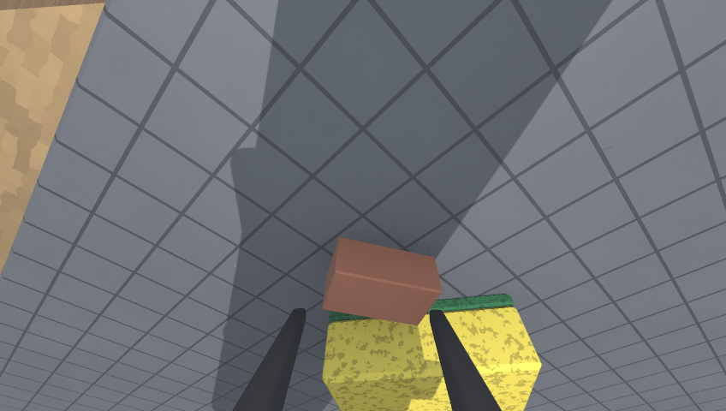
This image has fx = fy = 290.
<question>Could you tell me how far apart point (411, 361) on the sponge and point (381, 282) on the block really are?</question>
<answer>About 41 mm.</answer>
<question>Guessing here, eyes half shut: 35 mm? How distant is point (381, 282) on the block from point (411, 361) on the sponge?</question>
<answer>I get 41 mm.</answer>
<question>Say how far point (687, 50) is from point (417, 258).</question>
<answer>I get 98 mm.</answer>
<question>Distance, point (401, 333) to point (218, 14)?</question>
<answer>The distance is about 131 mm.</answer>
